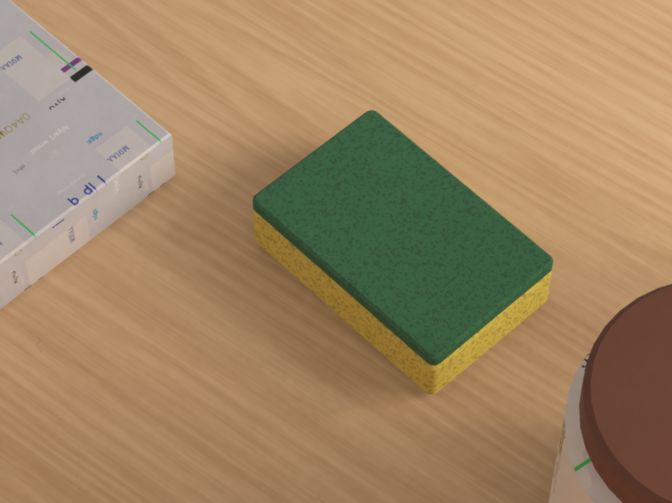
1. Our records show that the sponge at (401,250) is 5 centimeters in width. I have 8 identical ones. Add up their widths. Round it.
40 centimeters.
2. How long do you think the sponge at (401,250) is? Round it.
About 7 centimeters.
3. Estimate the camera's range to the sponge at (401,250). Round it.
About 59 centimeters.
